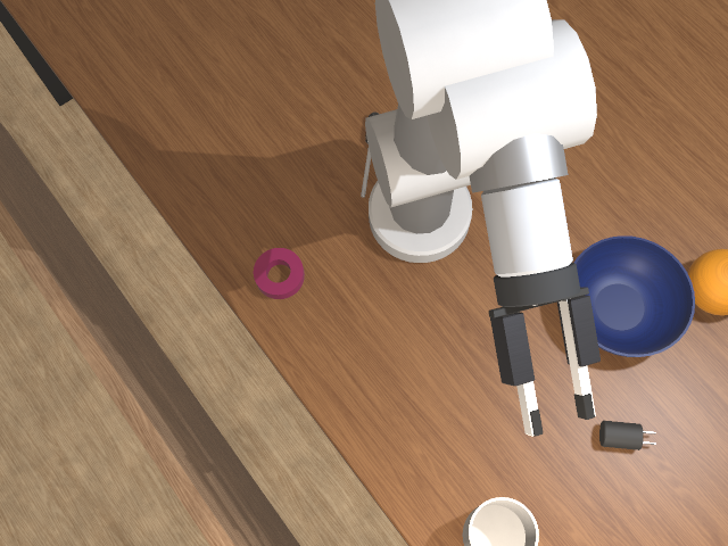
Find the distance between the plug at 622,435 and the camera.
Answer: 99.7 centimeters.
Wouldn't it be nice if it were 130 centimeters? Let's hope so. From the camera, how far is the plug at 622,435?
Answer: 99.7 centimeters.
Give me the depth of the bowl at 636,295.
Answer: 108 centimeters.
